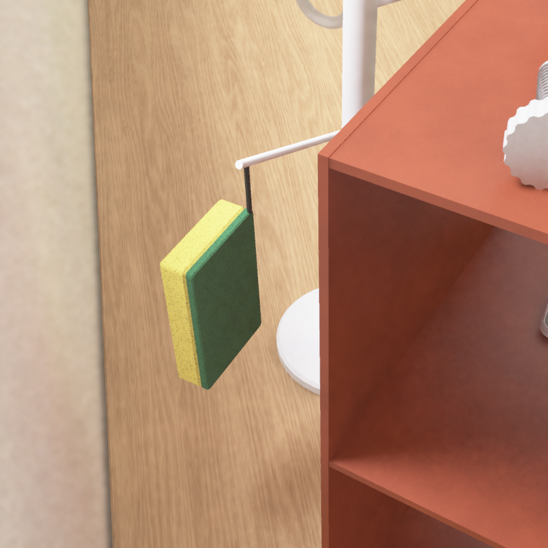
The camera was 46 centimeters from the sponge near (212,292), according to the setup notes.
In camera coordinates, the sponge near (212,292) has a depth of 46 centimeters.
